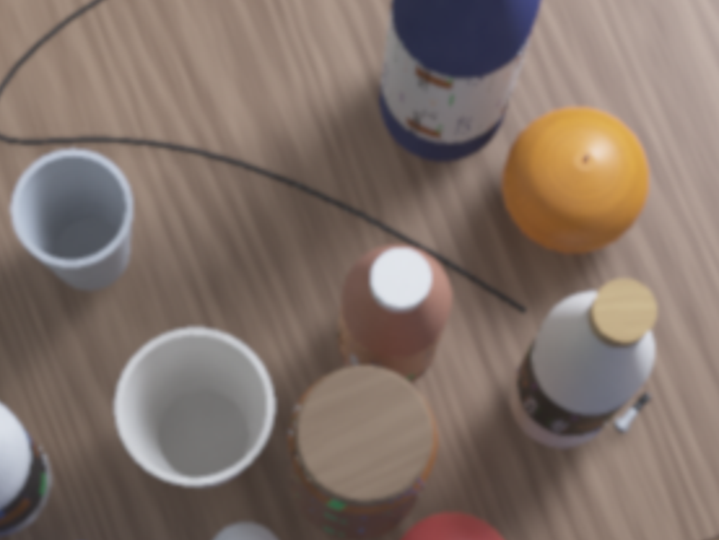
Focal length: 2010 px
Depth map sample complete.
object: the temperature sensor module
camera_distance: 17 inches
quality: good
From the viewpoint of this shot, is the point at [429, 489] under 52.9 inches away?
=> Yes
